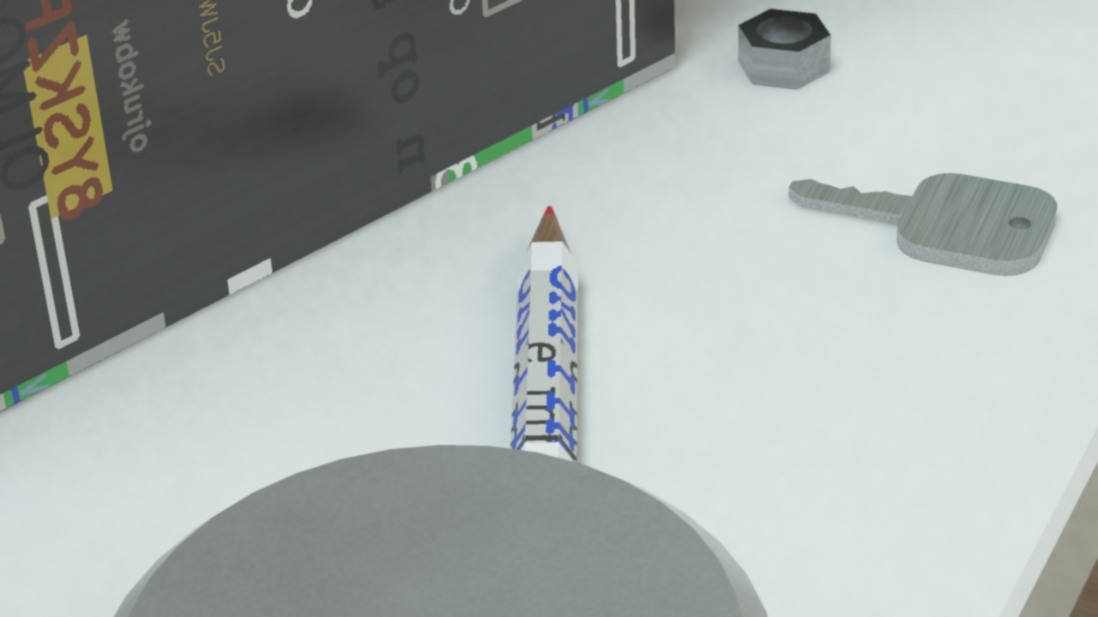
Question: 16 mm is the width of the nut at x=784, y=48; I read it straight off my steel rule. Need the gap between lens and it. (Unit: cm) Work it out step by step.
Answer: Actual size = 1.6 cm (your figure)
Edges: (738, 47), (829, 50)
Size in the image = √((829 - 738)² + (50 - 47)²) = 91 px
Focal length ≈ 2450 px
Depth = focal length · actual size / size in the image = 2450 · 1.6 / 91 = 43.1 cm
